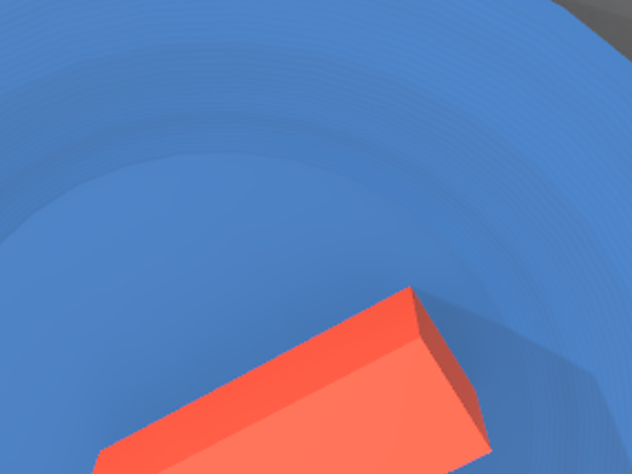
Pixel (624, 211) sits 19.9 cm from the camera.
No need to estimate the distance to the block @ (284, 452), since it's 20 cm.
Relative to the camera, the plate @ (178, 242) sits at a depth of 21.1 cm.
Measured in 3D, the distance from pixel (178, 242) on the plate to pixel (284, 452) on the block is 4.2 cm.
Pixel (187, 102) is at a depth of 19.8 cm.
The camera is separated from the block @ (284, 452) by 20 cm.
